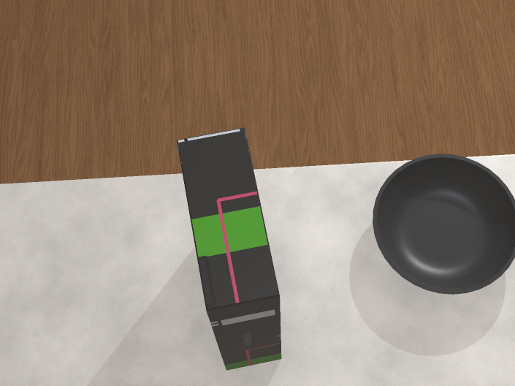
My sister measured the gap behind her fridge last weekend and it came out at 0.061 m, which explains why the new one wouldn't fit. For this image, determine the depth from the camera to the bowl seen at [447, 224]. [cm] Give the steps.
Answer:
Real size ≈ 11.0 cm
Edges: (394, 171), (499, 276)
Size in pixels = sqrt((499 - 394)^2 + (276 - 171)^2) = 148 px
Focal length ≈ 900 px
Distance from the camera = focal length * real size / size in pixels = 900 * 11.0 / 148 = 66.9 cm
